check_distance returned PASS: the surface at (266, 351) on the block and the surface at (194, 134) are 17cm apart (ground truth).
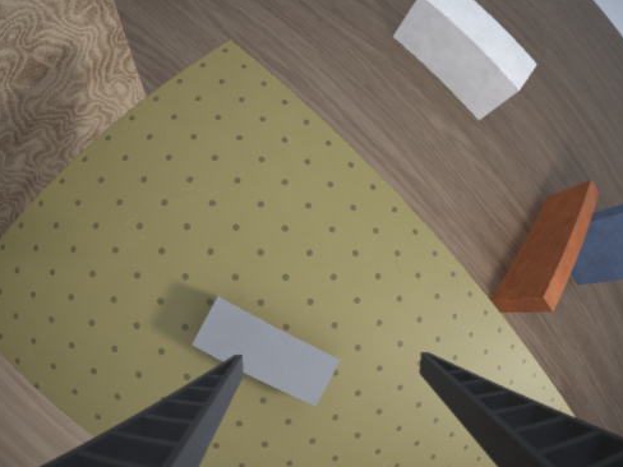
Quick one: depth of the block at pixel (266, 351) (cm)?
The camera is 21.5cm from the block at pixel (266, 351).
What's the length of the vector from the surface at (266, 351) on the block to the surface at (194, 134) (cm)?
The stated value is 17cm.
